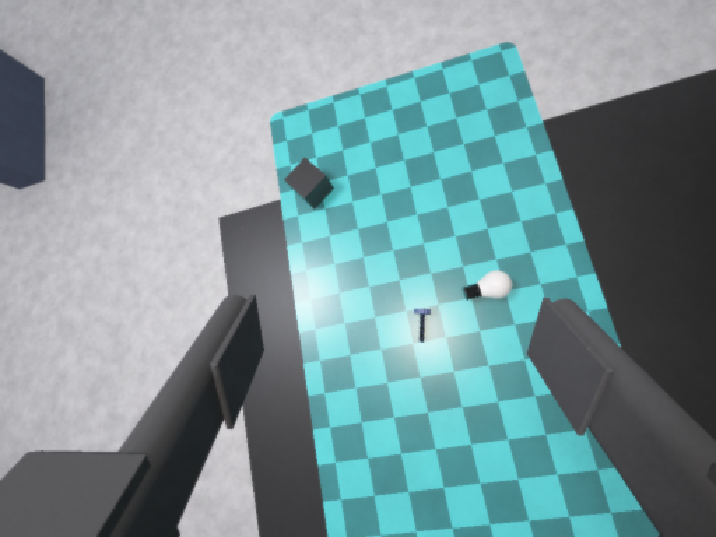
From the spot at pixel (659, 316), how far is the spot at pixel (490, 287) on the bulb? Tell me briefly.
Approximately 18 cm.

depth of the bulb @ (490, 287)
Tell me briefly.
I'd say 37 cm.

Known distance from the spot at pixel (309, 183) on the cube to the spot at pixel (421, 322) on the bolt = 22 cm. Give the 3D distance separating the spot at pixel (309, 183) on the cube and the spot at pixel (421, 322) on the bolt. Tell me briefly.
I get 22 cm.

